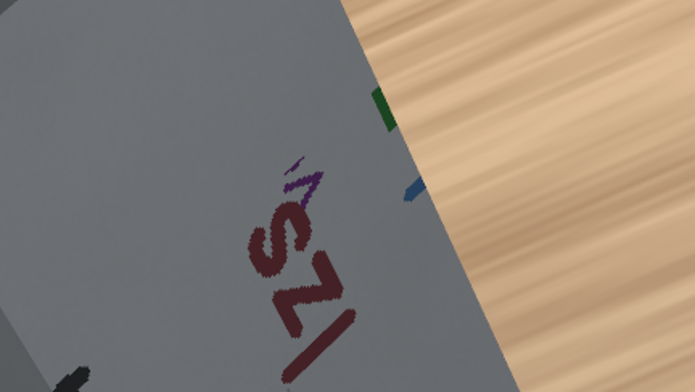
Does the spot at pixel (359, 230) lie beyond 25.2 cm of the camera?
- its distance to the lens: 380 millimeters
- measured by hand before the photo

yes

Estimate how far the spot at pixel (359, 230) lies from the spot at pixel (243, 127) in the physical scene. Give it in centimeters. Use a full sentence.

In the real scene, the spot at pixel (243, 127) and the spot at pixel (359, 230) are separated by 2.7 cm, point to point.

